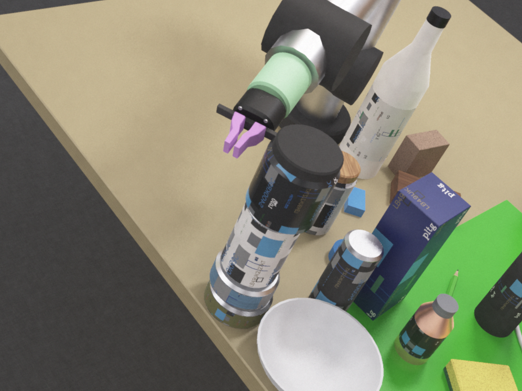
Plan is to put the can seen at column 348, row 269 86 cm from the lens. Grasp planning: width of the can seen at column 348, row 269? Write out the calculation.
Distance ≈ 107.4 cm
Endpoints: (331, 260), (366, 281)
Size in pixels = √((366 − 331)² + (281 − 260)²) = 41 px
Focal length ≈ 850 px
Physical size = distance × size in pixels ÷ focal length = 107.4 × 41 ÷ 850 = 5.2 cm
